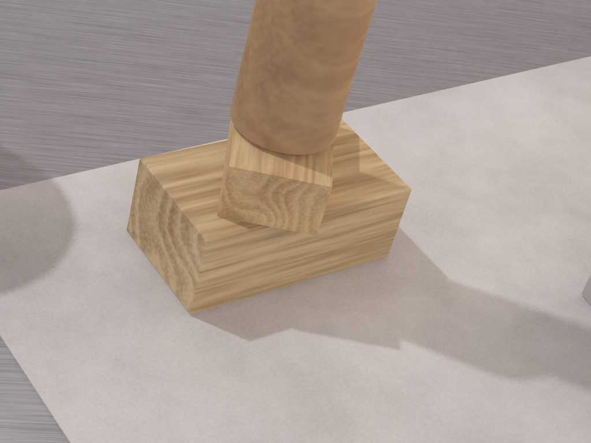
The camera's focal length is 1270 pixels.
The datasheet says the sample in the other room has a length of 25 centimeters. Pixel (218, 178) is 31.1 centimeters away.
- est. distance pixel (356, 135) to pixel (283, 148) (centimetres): 4.7
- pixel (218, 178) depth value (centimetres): 31.1
